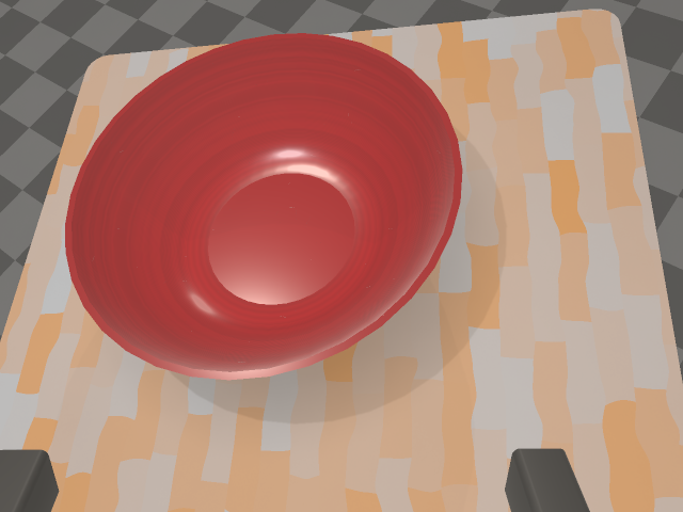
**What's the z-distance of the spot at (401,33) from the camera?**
The camera is 14.7 in from the spot at (401,33).

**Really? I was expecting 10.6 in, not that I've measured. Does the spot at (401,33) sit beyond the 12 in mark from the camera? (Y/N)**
Y

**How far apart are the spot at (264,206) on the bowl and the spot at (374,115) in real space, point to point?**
About 2.7 in.

